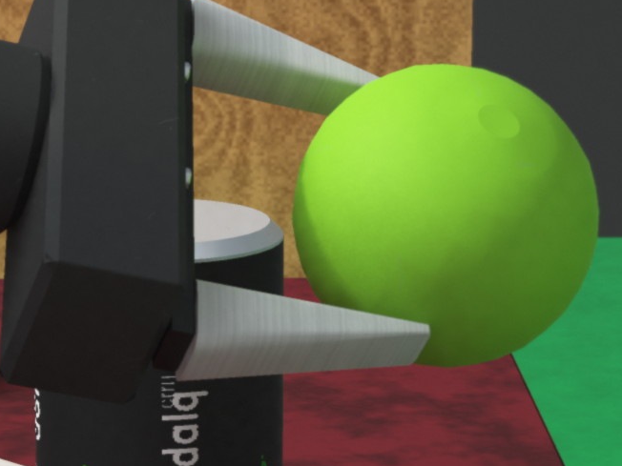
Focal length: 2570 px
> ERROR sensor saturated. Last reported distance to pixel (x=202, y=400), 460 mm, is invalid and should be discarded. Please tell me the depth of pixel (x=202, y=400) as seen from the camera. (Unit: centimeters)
About 73.2 cm
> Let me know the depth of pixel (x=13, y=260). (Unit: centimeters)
About 58.1 cm
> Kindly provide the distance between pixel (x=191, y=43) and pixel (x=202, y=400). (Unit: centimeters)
About 14.4 cm
